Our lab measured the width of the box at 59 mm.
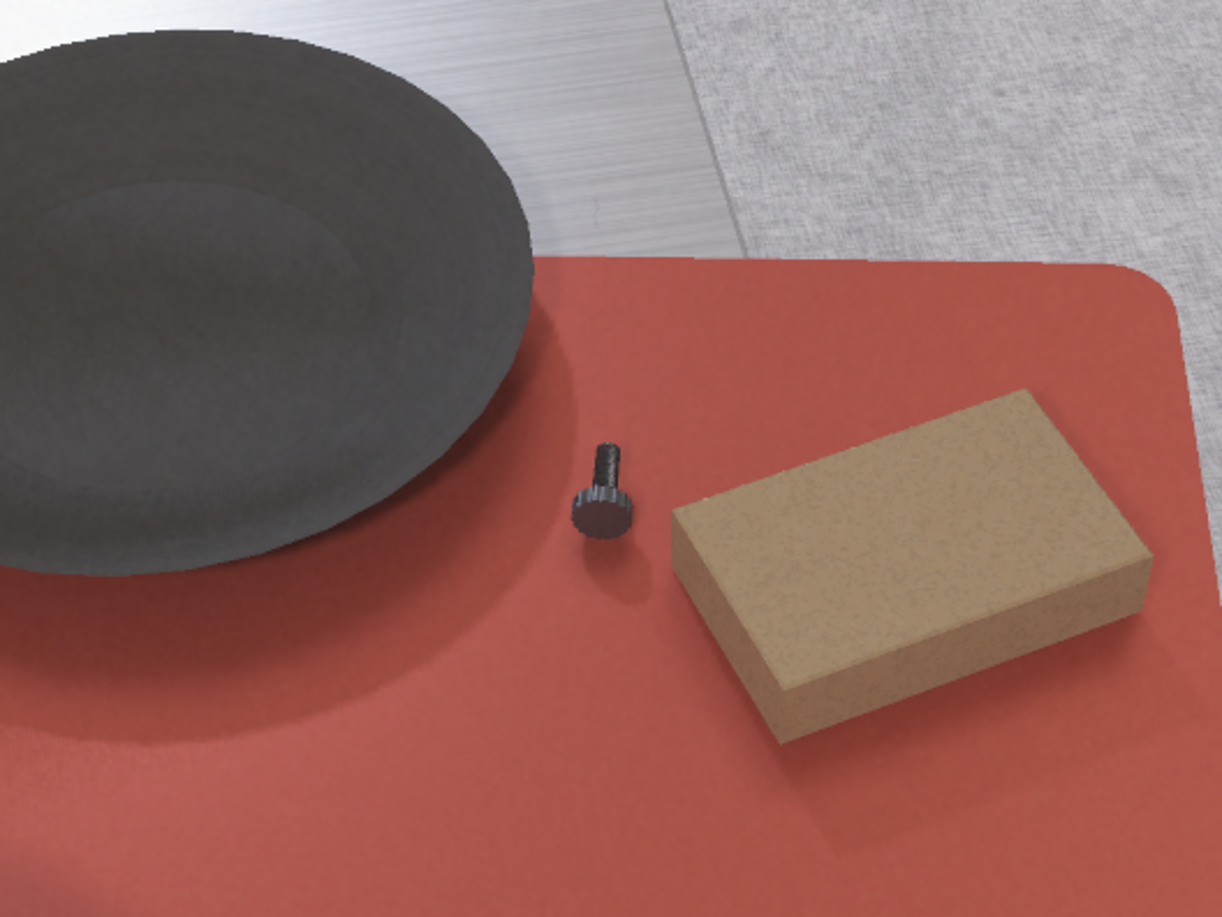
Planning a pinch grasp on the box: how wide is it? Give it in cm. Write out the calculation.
Real size ≈ 5.9 cm (as stated)
Answer: 5.9 cm
